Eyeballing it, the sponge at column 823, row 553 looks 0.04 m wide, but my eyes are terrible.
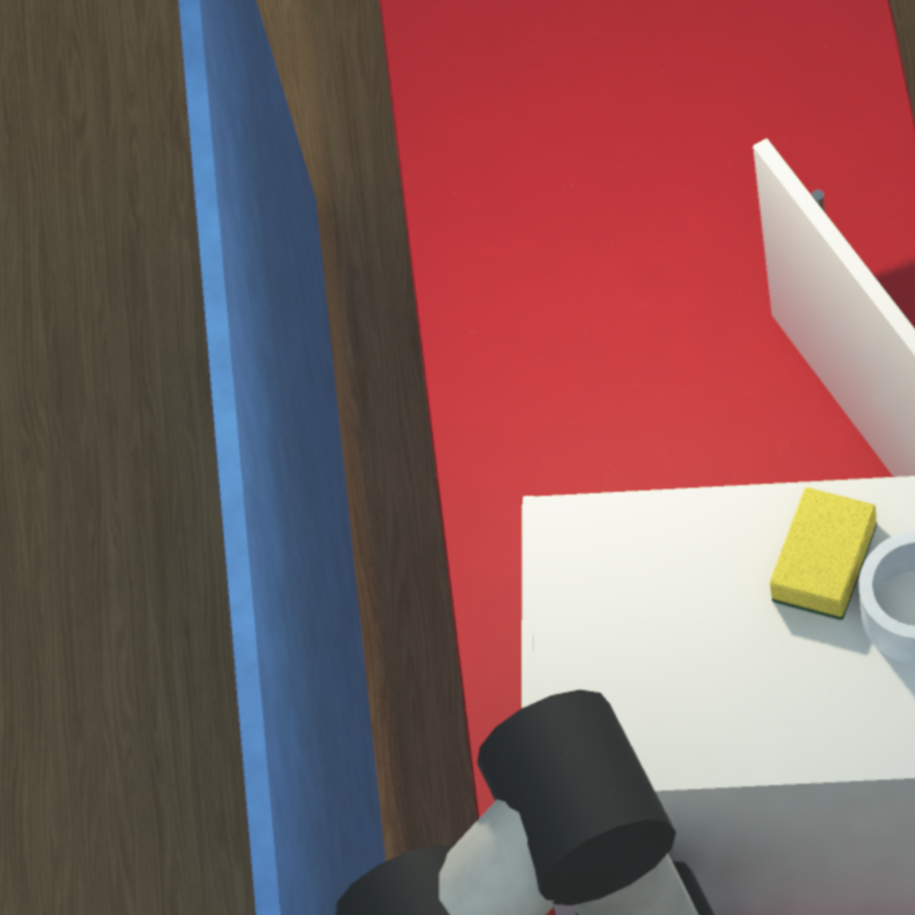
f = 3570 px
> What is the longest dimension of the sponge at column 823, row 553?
0.1 m
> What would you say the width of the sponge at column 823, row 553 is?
0.07 m
